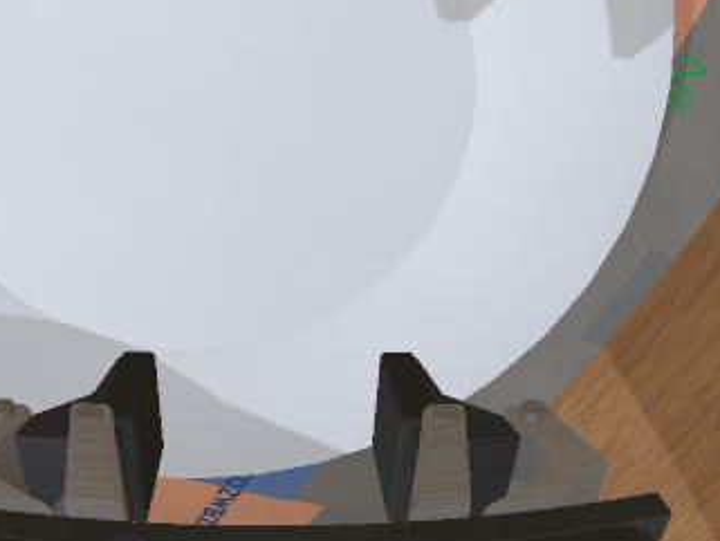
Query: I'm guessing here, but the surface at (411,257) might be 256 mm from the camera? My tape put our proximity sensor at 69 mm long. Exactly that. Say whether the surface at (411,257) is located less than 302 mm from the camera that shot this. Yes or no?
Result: yes
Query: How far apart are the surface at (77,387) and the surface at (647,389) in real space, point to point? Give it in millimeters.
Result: 547 mm
